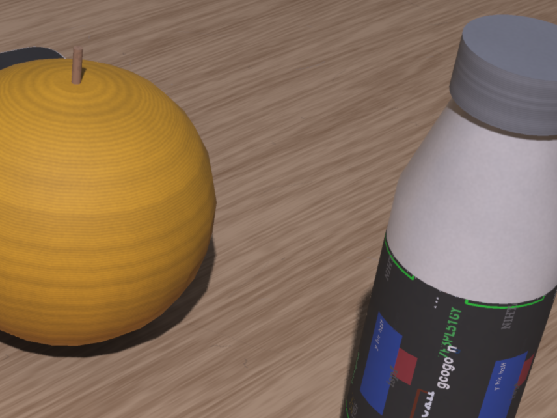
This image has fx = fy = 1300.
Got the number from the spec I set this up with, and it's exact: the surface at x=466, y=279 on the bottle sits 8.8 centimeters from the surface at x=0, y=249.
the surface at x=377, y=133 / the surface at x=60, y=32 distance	10.1 centimeters.
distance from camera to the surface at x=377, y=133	36.6 centimeters.
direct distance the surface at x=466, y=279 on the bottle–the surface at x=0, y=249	8.8 centimeters.
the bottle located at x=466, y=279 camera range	20.8 centimeters.
